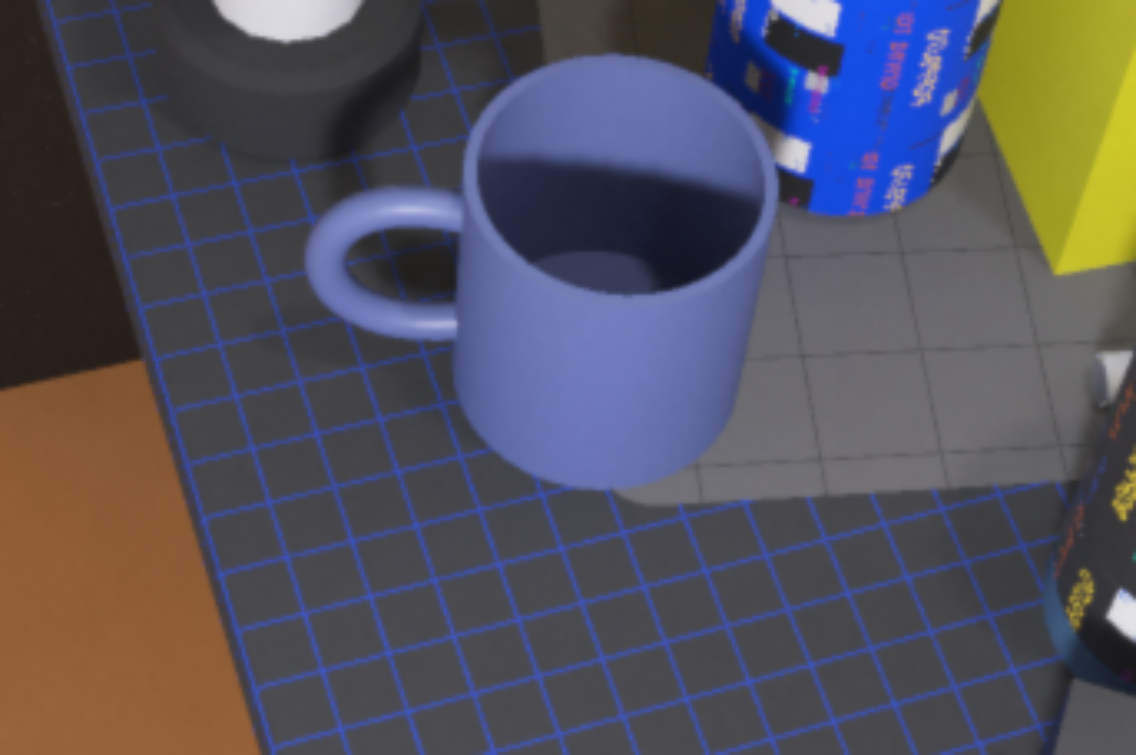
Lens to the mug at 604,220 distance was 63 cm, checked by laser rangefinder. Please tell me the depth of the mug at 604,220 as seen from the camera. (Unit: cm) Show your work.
Distance from the camera = 63.0 cm (your figure)
No estimate is needed, so the answer is 63.0 cm.
